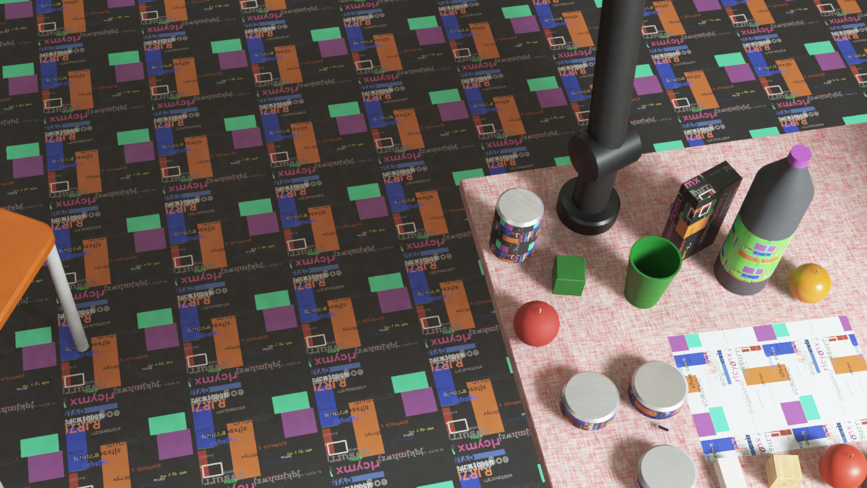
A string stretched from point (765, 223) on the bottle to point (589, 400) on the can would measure 0.37 metres.
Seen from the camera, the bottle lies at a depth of 1.81 metres.
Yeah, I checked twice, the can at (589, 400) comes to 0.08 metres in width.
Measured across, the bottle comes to 0.08 metres.
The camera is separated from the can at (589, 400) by 1.72 metres.
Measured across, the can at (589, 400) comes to 0.08 metres.
